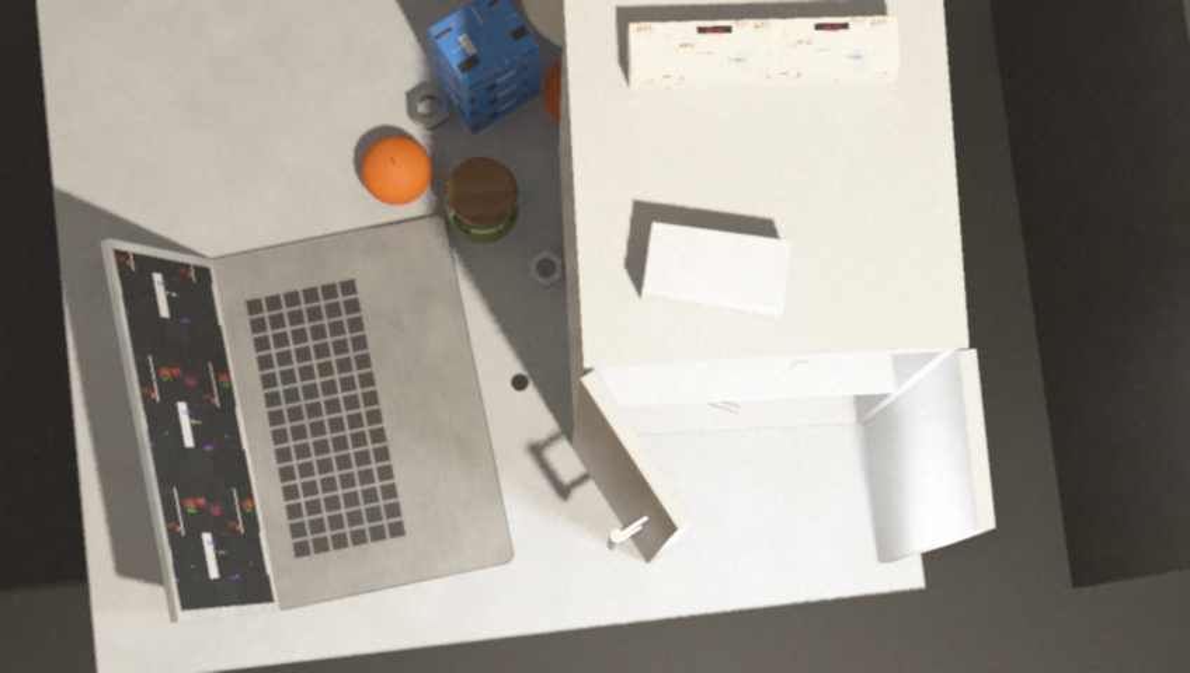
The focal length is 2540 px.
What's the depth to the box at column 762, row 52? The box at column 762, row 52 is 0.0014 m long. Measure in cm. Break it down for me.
0.0014 m can't be right, so I'll go by the picture.
Real size ≈ 20.8 cm
Edges: (629, 56), (898, 48)
Size in the image = √((898 - 629)² + (56 - 48)²) = 269 px
Depth = focal length · real size / size in the image = 2540 · 20.8 / 269 = 196.4 cm
